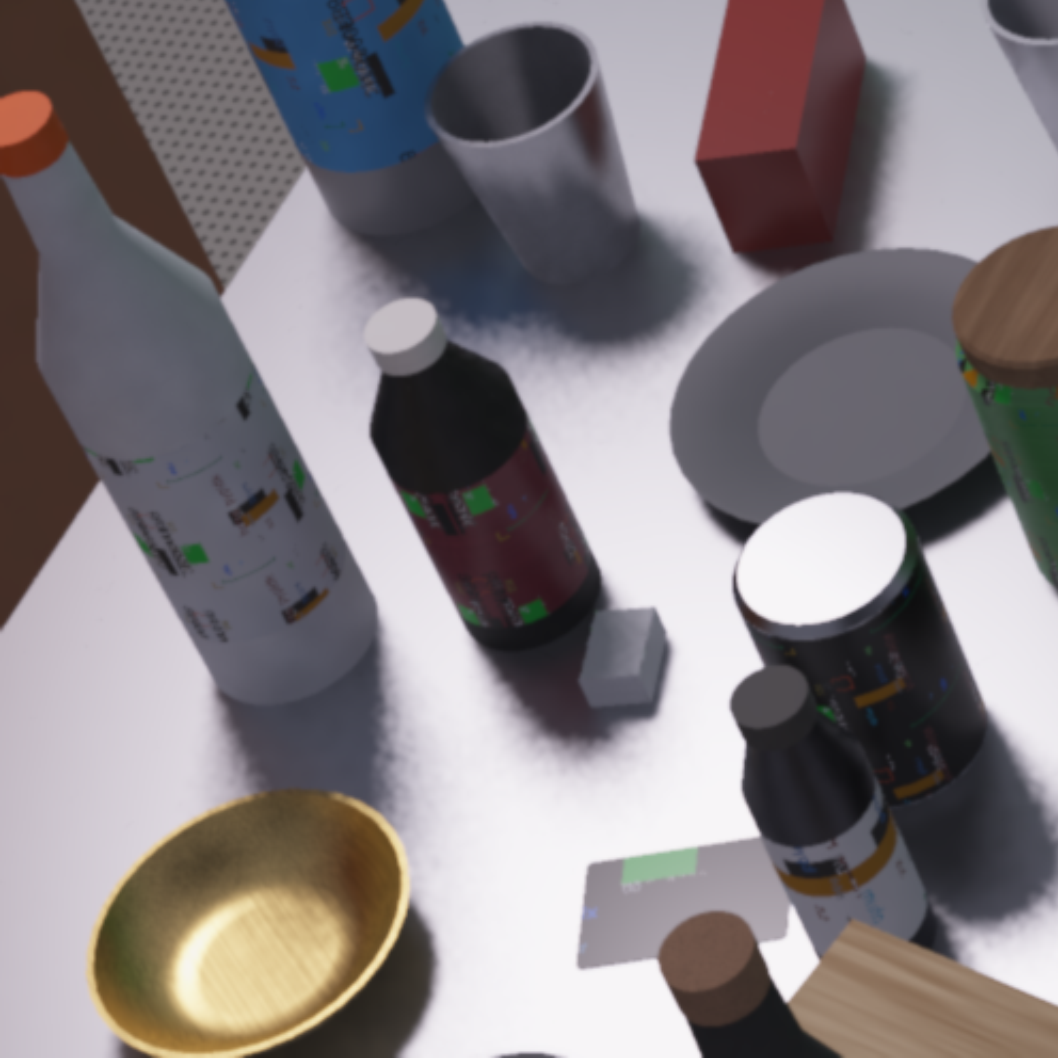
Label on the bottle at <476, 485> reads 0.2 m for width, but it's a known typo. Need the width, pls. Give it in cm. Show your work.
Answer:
Distance from the camera: about 208.3 cm
Opposite edges: (403, 507), (538, 439)
Size in the image = sqrt((538 - 403)^2 + (507 - 439)^2) = 151 px
Focal length: about 5180 px
Actual size = distance from the camera * size in the image / focal length = 208.3 * 151 / 5180 = 6.1 cm
